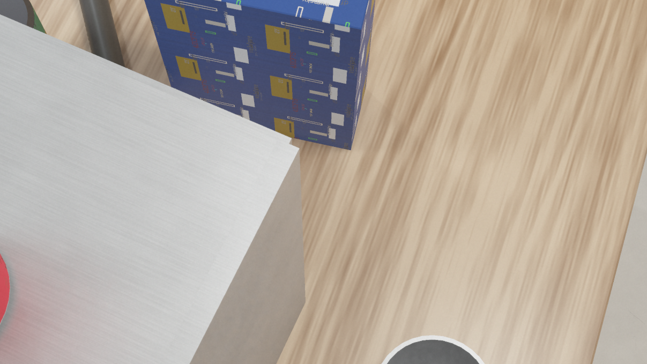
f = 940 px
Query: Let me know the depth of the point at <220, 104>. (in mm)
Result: about 773 mm
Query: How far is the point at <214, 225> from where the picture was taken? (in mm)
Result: about 449 mm
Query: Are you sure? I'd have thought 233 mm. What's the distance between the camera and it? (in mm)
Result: about 449 mm
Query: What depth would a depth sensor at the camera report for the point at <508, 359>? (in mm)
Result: about 735 mm
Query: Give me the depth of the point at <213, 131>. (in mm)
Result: about 467 mm
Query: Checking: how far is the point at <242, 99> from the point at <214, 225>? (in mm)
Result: about 317 mm
